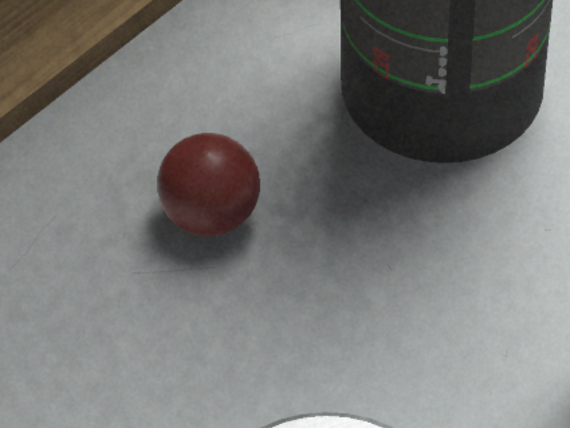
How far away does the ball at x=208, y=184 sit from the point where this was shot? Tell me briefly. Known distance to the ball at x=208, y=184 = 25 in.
The z-distance from the camera to the ball at x=208, y=184 is 25 in.
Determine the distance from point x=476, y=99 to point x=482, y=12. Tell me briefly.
The distance from point x=476, y=99 to point x=482, y=12 is 1.4 in.
